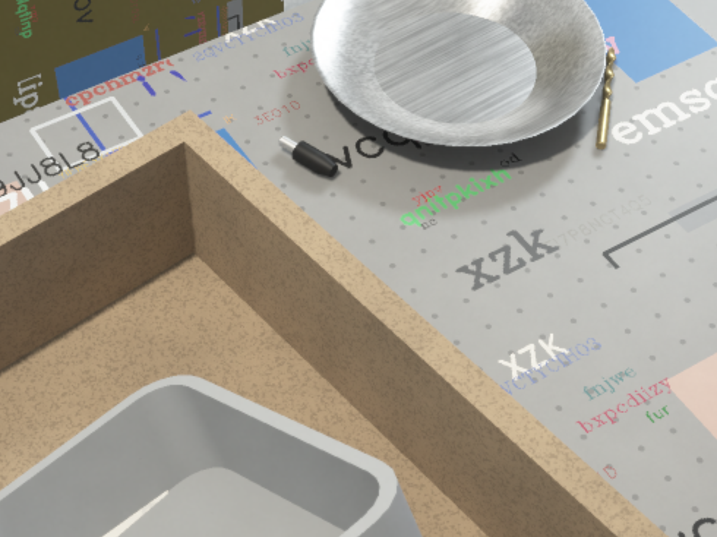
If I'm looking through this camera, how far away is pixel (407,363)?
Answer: 22.9 inches.
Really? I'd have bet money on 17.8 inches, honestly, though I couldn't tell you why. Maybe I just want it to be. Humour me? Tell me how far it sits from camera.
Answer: 22.9 inches.
